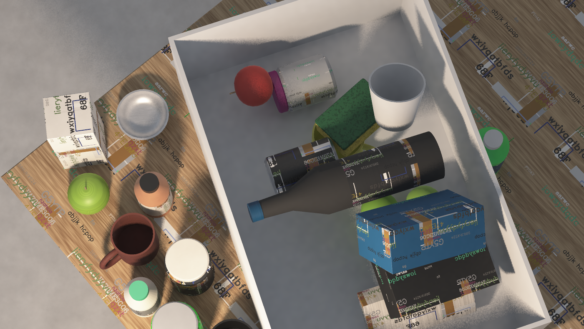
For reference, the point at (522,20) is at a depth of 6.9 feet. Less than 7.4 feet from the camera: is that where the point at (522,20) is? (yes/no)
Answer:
yes
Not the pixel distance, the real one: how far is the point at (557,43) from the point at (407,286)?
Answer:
1.5 feet
